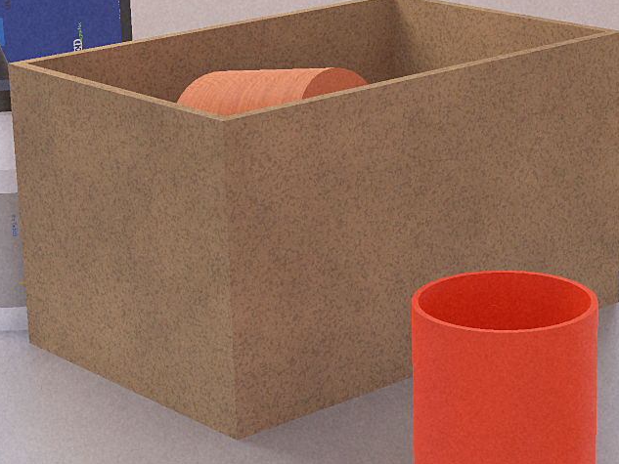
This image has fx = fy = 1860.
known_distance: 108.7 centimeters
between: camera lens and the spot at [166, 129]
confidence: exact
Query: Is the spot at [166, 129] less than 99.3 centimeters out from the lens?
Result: No.
